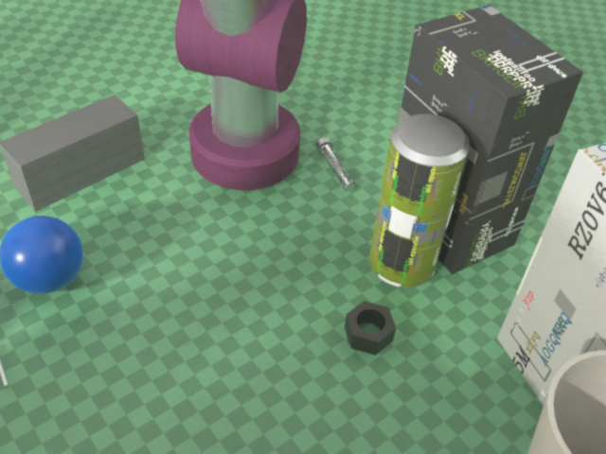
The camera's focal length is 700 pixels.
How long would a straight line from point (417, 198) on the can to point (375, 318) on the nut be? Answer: 10cm
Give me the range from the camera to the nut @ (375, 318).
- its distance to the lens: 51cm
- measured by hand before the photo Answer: 51cm
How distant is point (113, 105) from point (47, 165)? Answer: 8cm
